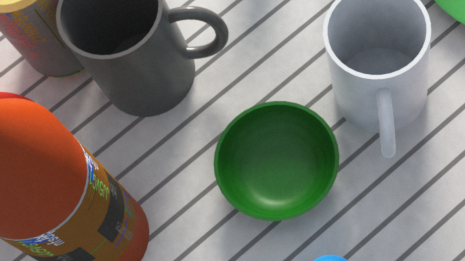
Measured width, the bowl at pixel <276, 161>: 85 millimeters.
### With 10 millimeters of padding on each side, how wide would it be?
105 millimeters.

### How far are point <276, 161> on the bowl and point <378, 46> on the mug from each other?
Around 112 millimeters.

